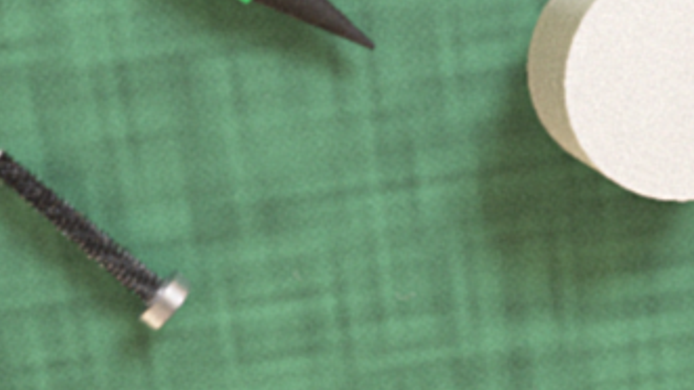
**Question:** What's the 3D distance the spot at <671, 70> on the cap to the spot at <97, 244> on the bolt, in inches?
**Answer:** 4

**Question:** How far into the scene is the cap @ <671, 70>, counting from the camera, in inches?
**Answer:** 8.1

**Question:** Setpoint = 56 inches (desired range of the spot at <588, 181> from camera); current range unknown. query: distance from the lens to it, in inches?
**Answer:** 9.2

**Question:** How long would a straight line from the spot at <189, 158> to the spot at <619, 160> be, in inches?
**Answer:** 2.9

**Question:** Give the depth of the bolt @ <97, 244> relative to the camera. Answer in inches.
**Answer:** 8.6

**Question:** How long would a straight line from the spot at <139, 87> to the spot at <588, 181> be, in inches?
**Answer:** 3.3

